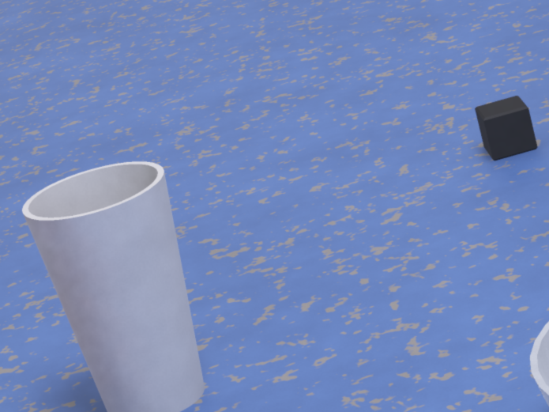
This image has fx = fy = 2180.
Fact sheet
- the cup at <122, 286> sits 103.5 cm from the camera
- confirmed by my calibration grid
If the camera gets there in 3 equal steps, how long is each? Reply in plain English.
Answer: That would be 34.5 cm.
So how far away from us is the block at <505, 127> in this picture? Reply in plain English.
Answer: 128.7 cm from the camera.
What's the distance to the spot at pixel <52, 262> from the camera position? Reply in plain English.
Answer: The depth is 104.1 cm.
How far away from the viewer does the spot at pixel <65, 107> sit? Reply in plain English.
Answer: The camera is 166.3 cm from the spot at pixel <65, 107>.
